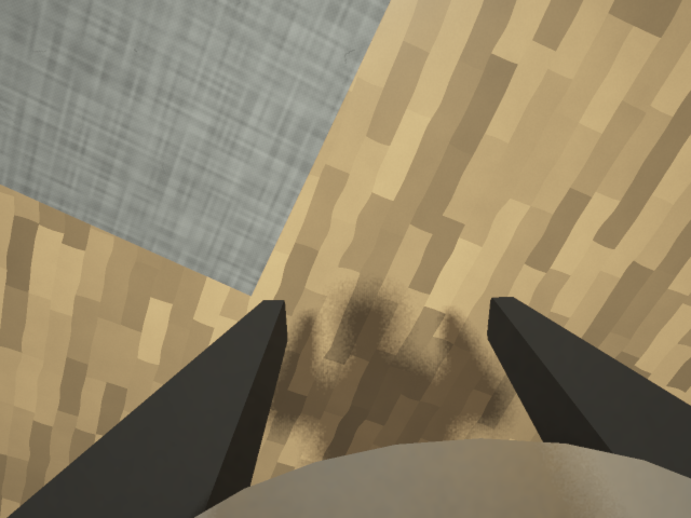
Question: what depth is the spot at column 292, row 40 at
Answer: ~0.188 m

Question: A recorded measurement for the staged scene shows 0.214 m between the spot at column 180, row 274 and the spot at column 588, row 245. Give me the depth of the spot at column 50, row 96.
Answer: ~0.198 m

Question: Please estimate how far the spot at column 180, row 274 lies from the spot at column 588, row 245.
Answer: 0.214 m

